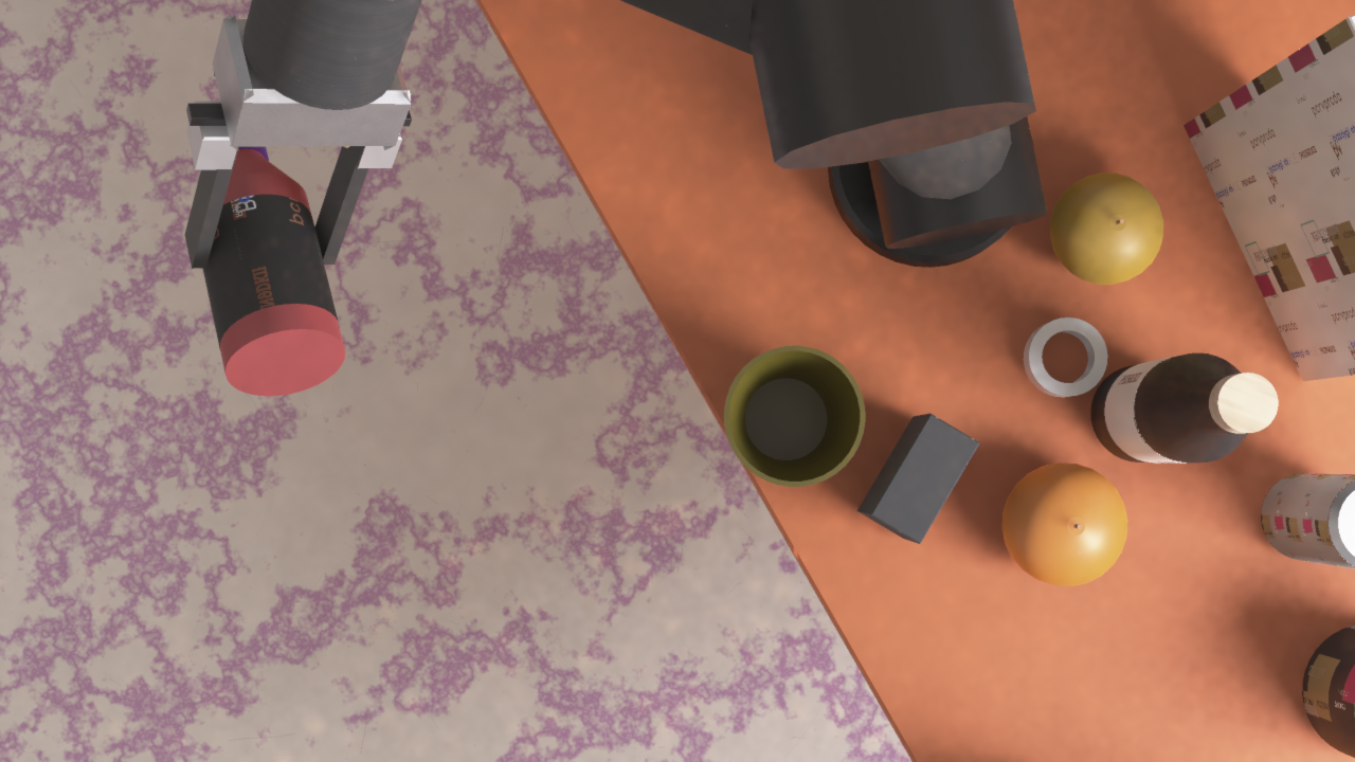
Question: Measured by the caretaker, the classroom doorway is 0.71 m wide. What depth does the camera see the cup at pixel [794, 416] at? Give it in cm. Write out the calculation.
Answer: True size ≈ 8.0 cm
Edge pixels: (724, 416), (864, 416)
Apparent size = 864 − 724 = 140 px
Focal length ≈ 1990 px
Depth = focal length × true size / apparent size = 1990 × 8.0 / 140 = 113.7 cm
